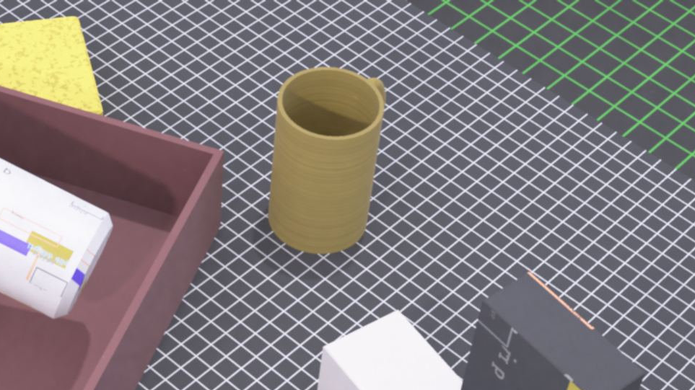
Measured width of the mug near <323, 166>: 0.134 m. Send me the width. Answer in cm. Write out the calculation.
True size ≈ 13.4 cm (given)
So the width is 13.4 cm.
